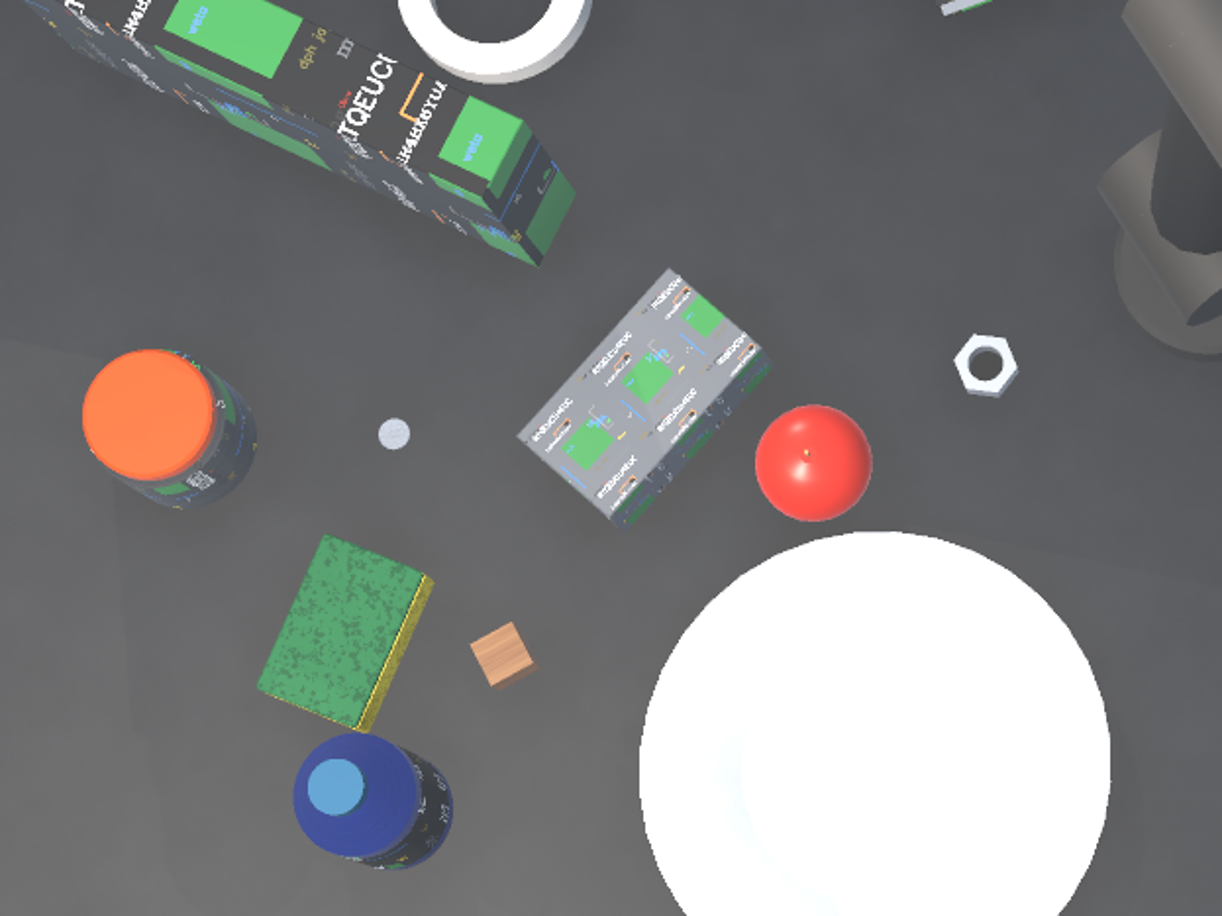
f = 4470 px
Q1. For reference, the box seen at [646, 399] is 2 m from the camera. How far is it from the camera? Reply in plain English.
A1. Depth: 2 m.

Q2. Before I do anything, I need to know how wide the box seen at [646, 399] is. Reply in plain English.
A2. 0.06 m wide.

